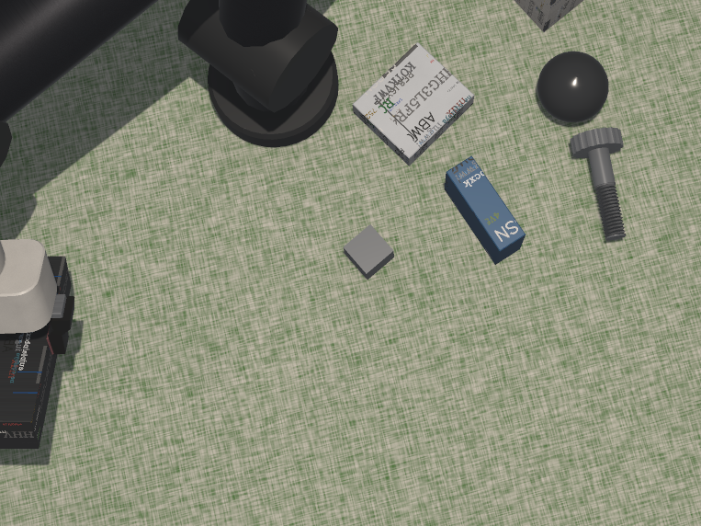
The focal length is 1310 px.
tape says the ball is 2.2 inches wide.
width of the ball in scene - 2.2 inches
